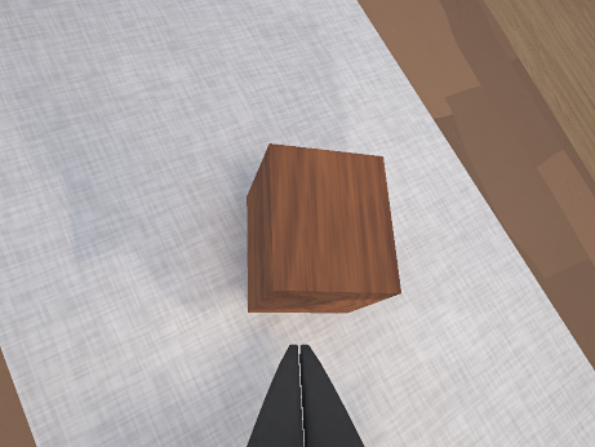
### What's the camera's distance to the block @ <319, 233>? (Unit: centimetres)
Approximately 14.7 centimetres

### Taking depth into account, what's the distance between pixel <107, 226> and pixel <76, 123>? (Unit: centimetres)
Approximately 5.5 centimetres

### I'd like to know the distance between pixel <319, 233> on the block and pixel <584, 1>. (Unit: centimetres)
Approximately 194.9 centimetres

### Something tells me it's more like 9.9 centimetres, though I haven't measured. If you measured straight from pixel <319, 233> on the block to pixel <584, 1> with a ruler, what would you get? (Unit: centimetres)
Approximately 194.9 centimetres

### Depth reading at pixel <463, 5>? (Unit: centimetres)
Approximately 31.2 centimetres

